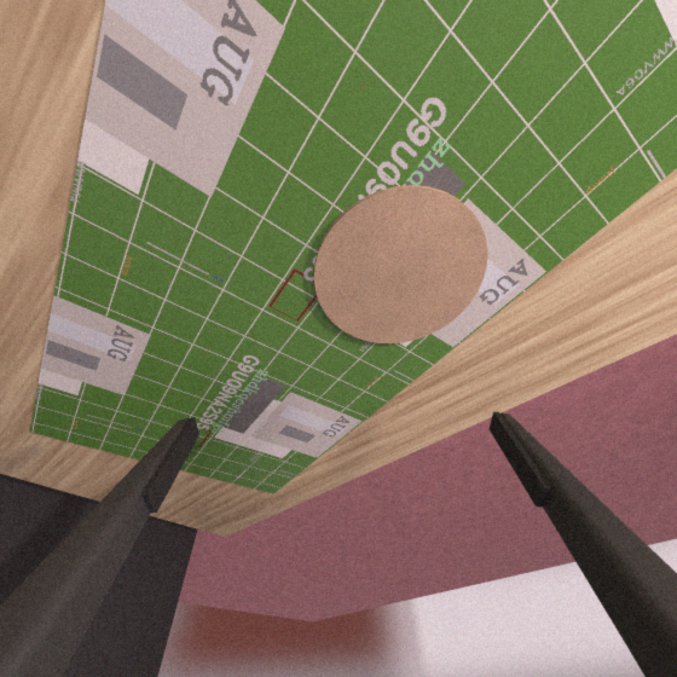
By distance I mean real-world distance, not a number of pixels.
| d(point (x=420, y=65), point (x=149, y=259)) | 15.3 cm |
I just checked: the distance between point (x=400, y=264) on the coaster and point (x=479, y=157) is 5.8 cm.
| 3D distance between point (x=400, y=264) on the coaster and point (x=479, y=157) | 5.8 cm |
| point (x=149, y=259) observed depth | 16.6 cm |
